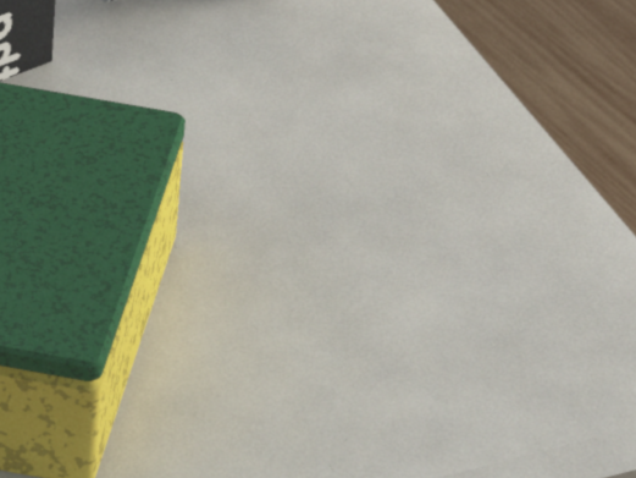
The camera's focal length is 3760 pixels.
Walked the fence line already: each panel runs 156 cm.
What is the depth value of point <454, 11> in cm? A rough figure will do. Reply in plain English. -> Along the camera's viewing axis, point <454, 11> is 313 cm out.
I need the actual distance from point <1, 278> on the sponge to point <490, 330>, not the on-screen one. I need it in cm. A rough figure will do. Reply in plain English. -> The straight-line distance between point <1, 278> on the sponge and point <490, 330> is 13 cm.
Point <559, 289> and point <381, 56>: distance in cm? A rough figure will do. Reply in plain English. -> The direct distance between point <559, 289> and point <381, 56> works out to 11 cm.
